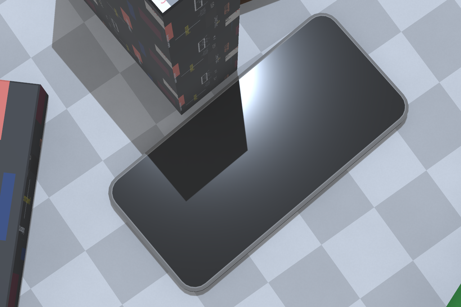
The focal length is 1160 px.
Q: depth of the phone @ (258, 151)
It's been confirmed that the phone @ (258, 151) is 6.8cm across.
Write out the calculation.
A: Real span = 6.8 cm, as given
Edges: (212, 96), (304, 204)
Apparent span = sqrt((304 - 212)^2 + (204 - 96)^2) = 142 px
Depth = focal length * real span / apparent span = 1160 * 6.8 / 142 = 55.5 cm
